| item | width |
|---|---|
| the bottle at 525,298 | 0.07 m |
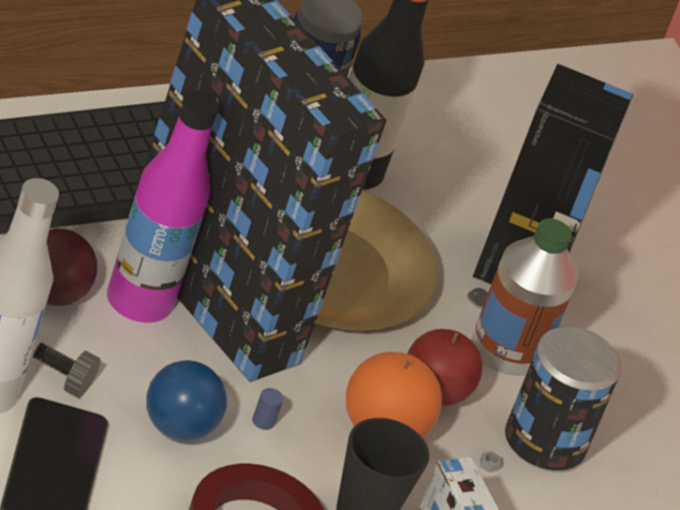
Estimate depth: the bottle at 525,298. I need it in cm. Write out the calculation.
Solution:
Real size = 7.0 cm (your figure)
Edge pixels: (493, 281), (565, 310)
Size in the image = √((565 - 493)² + (310 - 281)²) = 78 px
Focal length ≈ 4530 px
Depth = focal length × real size / size in the image = 4530 × 7.0 / 78 = 406.5 cm
